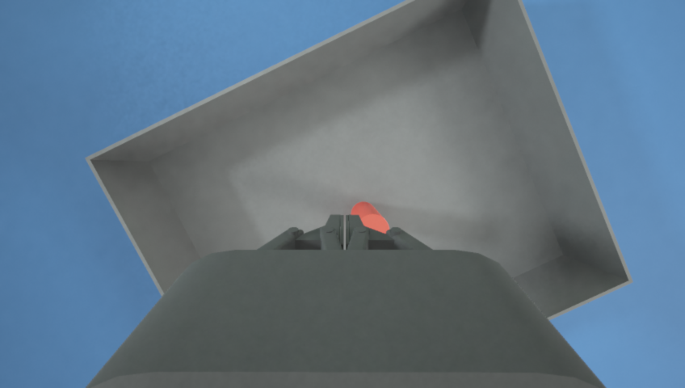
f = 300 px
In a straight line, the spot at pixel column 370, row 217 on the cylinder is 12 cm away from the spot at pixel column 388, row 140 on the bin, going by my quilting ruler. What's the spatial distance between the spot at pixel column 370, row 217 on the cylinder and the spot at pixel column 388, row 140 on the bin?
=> 12 cm
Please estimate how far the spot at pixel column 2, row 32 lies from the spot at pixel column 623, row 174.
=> 70.6 cm
